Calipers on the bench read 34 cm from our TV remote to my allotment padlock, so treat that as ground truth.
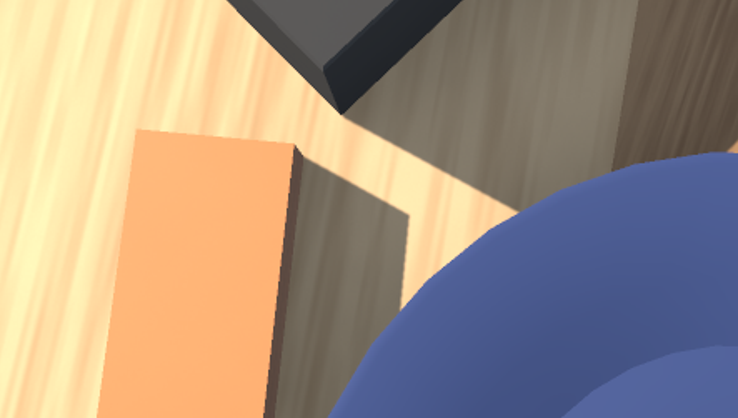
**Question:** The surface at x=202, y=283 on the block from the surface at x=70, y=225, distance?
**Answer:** 4.9 cm

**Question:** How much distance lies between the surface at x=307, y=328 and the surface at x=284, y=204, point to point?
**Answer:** 3.9 cm

